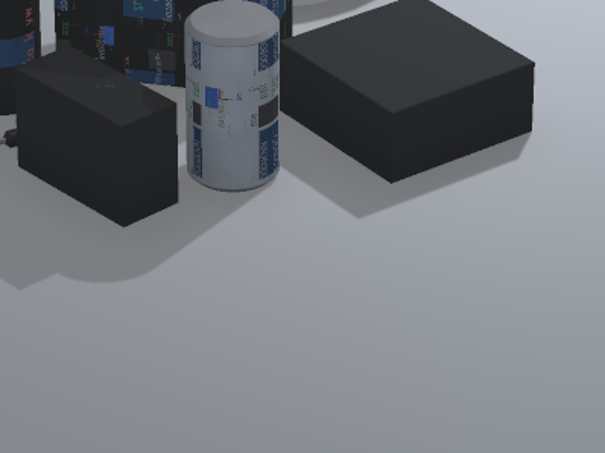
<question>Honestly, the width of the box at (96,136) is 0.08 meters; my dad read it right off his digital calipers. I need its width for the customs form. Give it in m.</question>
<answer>Width-wise, the box at (96,136) comes in at 0.08 meters.</answer>
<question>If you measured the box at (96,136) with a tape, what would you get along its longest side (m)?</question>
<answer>The span of the box at (96,136) along its longest direction is 0.11 meters.</answer>
